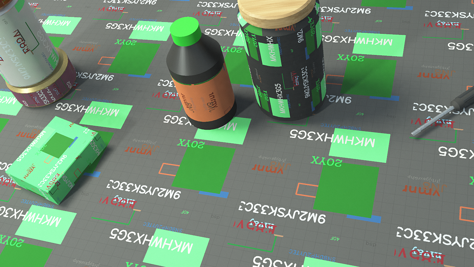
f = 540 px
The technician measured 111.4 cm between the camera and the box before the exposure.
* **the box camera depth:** 111.4 cm.
